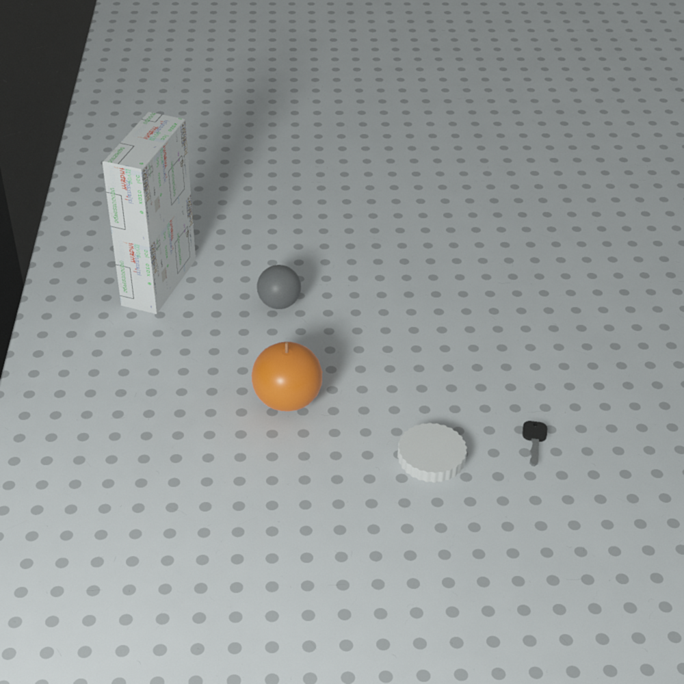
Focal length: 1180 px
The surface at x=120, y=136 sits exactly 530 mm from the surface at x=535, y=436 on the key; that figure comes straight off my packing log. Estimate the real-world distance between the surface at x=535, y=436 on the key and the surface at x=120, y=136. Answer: 530 mm
